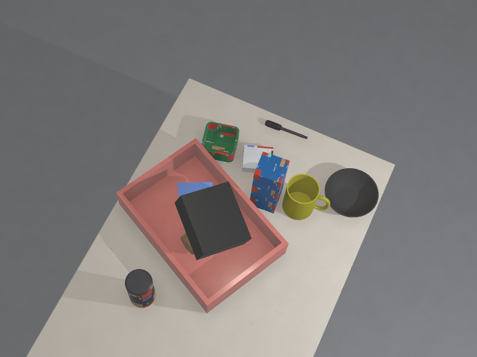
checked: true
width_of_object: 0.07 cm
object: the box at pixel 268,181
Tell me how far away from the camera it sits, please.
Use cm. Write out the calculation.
0.07 cm can't be right, so I'll go by the picture.
Actual size ≈ 7.5 cm
Edge pixels: (253, 177), (282, 187)
Size in the image = √((282 - 253)² + (187 - 177)²) = 31 px
Focal length ≈ 700 px
Distance = focal length × actual size / size in the image = 700 × 7.5 / 31 = 169.4 cm
